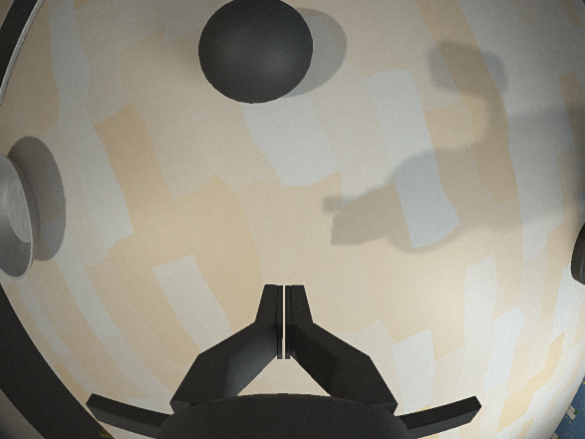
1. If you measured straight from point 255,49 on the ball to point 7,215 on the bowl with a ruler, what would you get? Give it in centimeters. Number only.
32.5
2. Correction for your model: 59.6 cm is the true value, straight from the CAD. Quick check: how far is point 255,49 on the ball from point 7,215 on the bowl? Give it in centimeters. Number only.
59.6
